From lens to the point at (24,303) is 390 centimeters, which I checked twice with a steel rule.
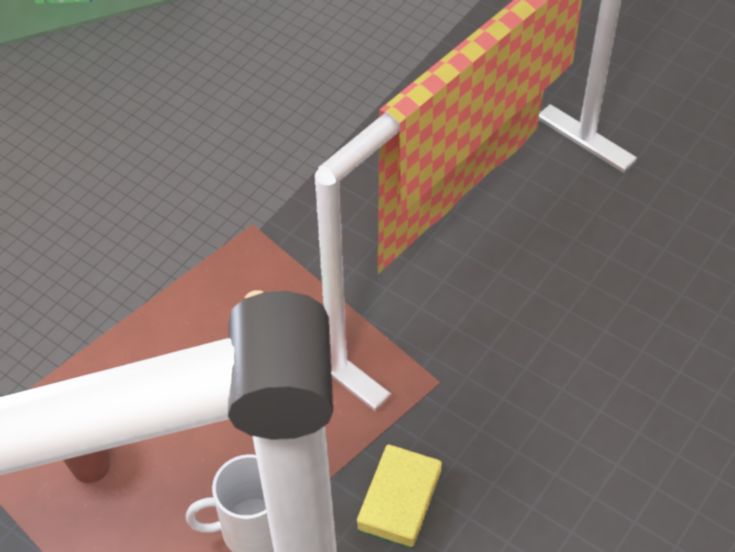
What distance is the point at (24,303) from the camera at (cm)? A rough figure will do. 390 centimeters.
